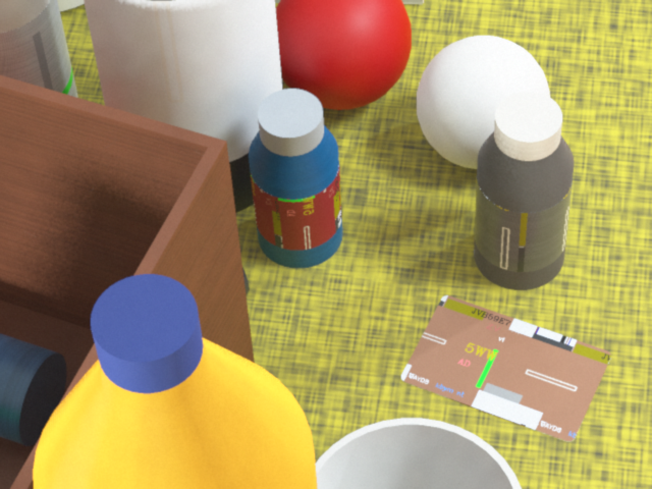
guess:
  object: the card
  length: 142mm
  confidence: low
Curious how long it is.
About 86mm.
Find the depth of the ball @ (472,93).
About 902mm.
